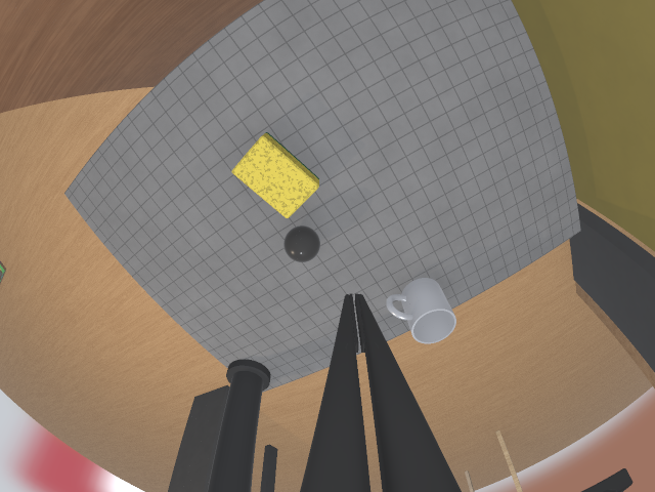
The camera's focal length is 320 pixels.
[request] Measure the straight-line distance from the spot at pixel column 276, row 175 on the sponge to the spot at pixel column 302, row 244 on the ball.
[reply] Roughly 94 mm in a straight line.
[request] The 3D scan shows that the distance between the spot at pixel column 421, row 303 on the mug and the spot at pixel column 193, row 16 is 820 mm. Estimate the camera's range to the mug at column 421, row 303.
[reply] Depth: 450 mm.
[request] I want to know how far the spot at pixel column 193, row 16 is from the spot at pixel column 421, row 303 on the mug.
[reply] 820 mm
